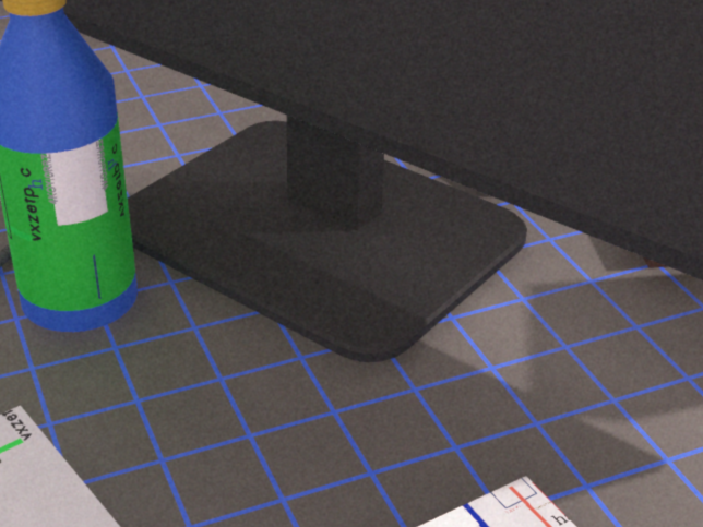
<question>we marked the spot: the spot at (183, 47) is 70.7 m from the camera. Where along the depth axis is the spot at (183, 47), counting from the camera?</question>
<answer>About 70.7cm, going by the photo. Is 70.7 m a typo?</answer>
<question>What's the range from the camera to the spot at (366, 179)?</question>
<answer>Around 68.9cm.</answer>
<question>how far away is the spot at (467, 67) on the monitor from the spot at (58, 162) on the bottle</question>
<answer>Somewhere around 21cm.</answer>
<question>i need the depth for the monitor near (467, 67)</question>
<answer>Roughly 58.2cm.</answer>
